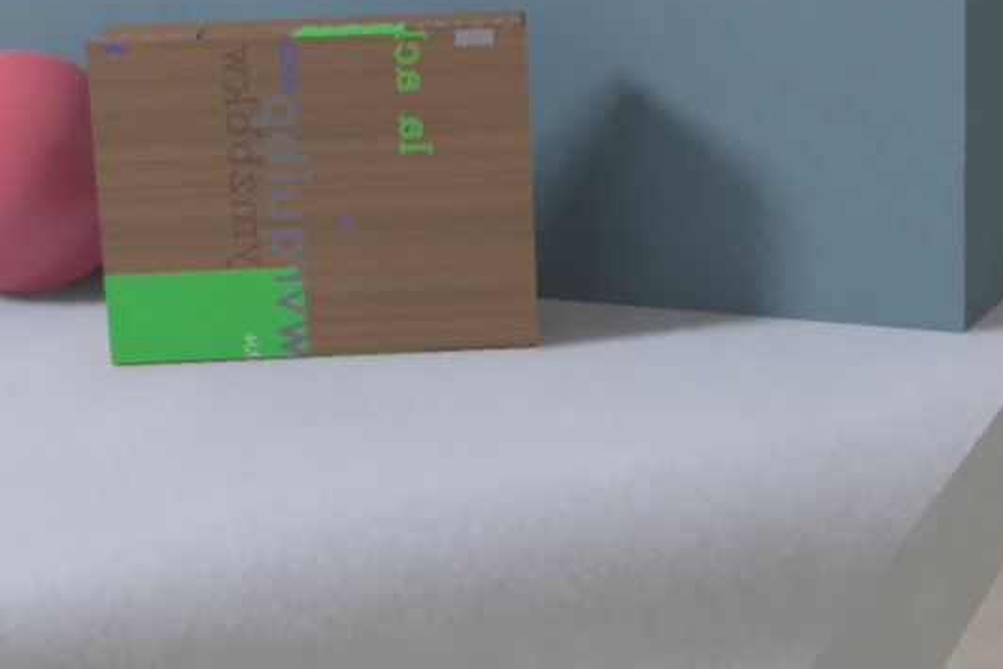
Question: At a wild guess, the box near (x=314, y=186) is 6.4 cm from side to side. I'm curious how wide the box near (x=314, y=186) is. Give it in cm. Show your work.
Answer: Depth ≈ 43.7 cm
Endpoints: (99, 196), (531, 177)
Span in pixels = √((531 − 99)² + (196 − 177)²) = 432 px
Focal length ≈ 2160 px
Real span = depth × span in pixels / focal length = 43.7 × 432 / 2160 = 8.7 cm
